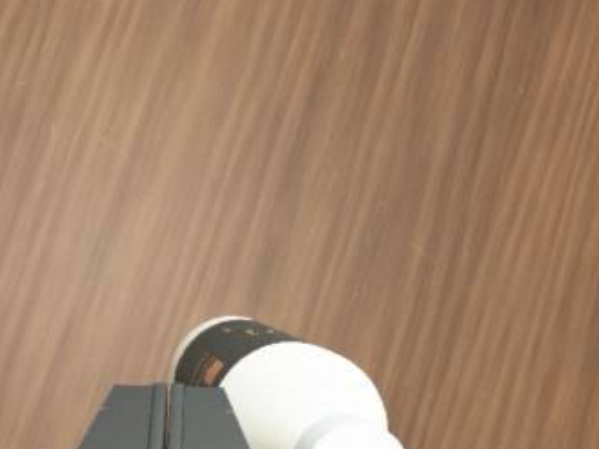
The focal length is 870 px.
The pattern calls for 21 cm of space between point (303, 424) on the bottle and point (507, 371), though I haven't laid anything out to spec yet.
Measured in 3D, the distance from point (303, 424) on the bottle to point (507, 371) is 20 cm.
